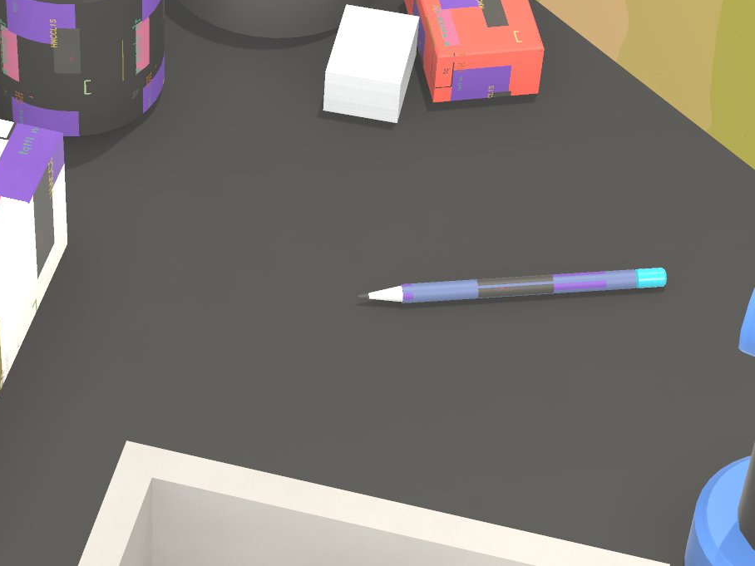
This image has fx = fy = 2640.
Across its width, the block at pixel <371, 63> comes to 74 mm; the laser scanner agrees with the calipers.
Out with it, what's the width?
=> 74 mm
